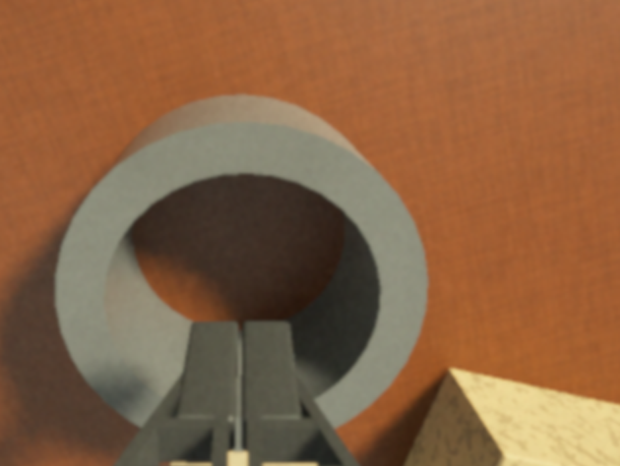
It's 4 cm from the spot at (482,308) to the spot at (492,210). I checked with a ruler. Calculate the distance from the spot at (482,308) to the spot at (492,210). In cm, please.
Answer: 4 cm
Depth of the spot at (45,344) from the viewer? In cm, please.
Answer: 19.8 cm
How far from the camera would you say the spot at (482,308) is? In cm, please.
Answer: 21.9 cm
